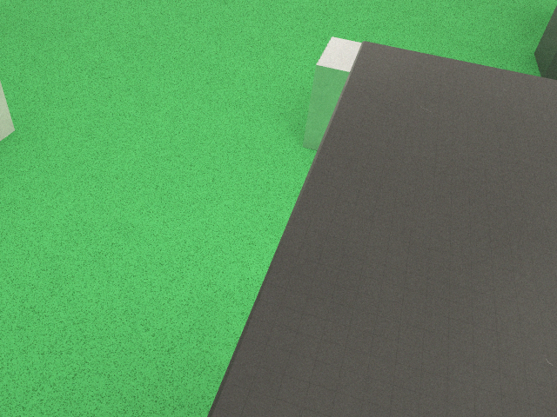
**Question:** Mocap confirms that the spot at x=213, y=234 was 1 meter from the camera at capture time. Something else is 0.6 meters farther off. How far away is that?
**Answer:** 1.6 meters

